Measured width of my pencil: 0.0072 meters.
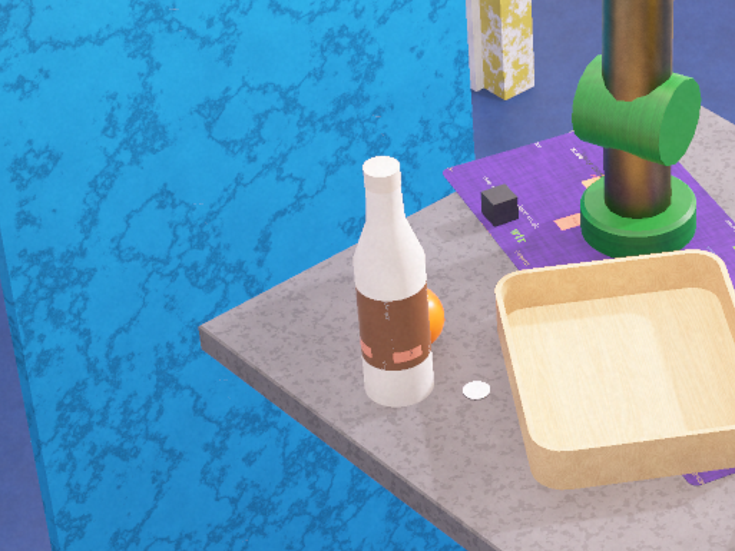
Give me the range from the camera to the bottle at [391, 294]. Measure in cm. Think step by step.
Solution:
Physical size ≈ 5.8 cm
Endpoints: (356, 284), (426, 278)
Apparent size = √((426 − 356)² + (284 − 278)²) = 70 px
Focal length ≈ 2760 px
Distance from the camera = focal length × physical size / apparent size = 2760 × 5.8 / 70 = 228.7 cm
